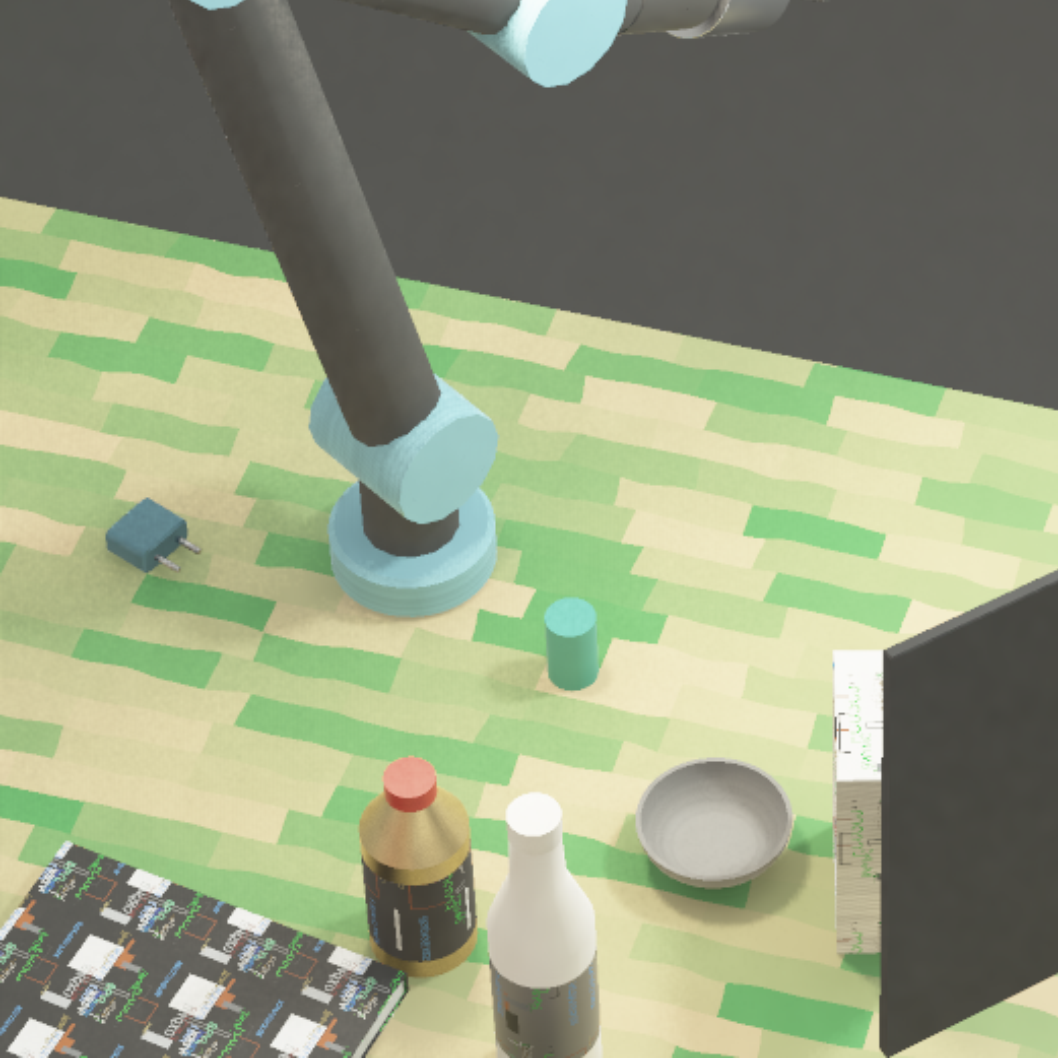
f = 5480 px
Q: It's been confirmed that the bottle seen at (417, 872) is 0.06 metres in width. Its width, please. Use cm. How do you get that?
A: Real size = 6.0 cm (from the question)
Answer: 6.0 cm
